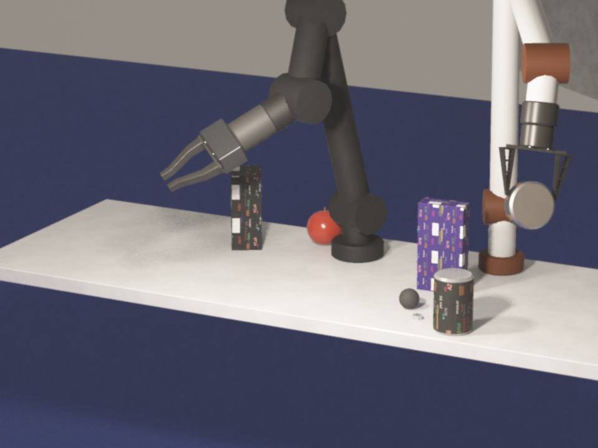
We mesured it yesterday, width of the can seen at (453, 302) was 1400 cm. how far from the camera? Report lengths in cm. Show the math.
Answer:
1400 cm can't be right, so I'll go by the picture.
True size ≈ 7.2 cm
Endpoints: (433, 301), (473, 302)
Size in pixels = √((473 − 433)² + (302 − 301)²) = 40 px
Focal length ≈ 1780 px
Distance = focal length × true size / size in pixels = 1780 × 7.2 / 40 = 320.4 cm
